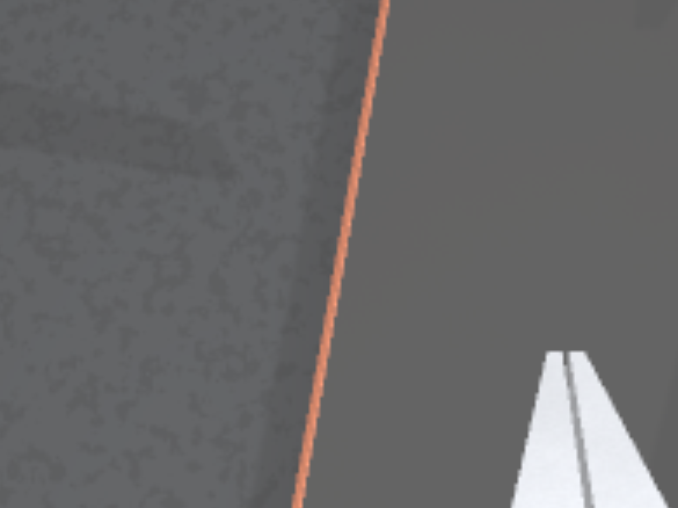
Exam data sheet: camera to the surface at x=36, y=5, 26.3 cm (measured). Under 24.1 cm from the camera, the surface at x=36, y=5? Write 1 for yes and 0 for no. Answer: 0
